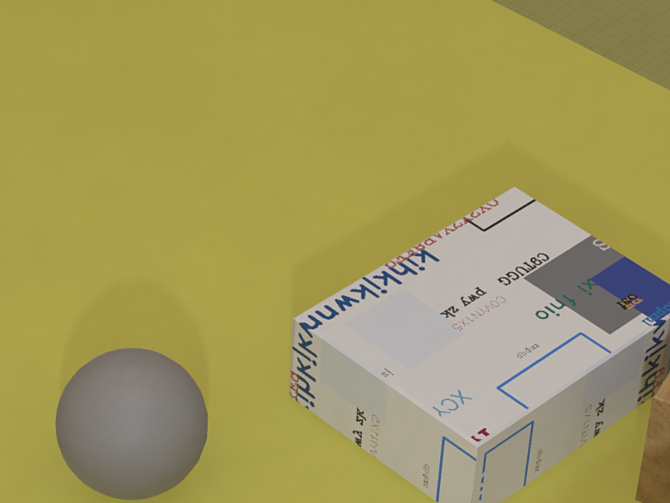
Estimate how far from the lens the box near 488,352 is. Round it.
71 centimeters

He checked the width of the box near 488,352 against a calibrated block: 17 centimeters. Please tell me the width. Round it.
17 centimeters

